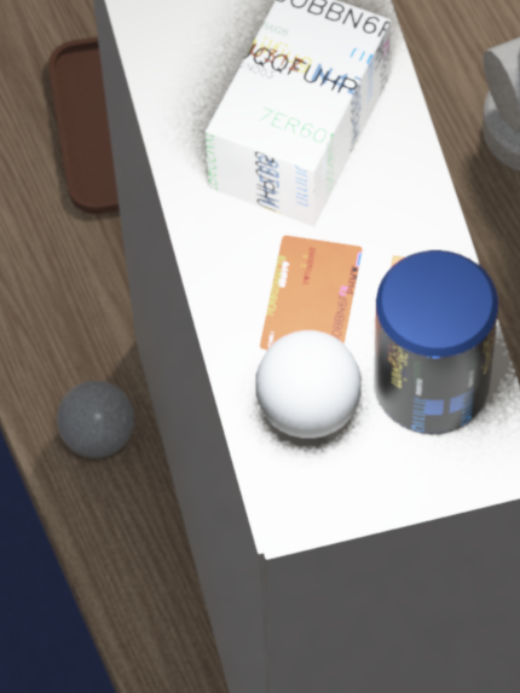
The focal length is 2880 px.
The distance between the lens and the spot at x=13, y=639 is 3.4 metres.
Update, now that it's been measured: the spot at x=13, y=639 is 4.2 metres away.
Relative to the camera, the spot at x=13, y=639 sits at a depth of 4.2 metres.
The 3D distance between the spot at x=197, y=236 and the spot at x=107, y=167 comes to 0.94 metres.
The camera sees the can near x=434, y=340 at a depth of 2.11 metres.
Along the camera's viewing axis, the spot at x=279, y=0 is 2.31 metres out.
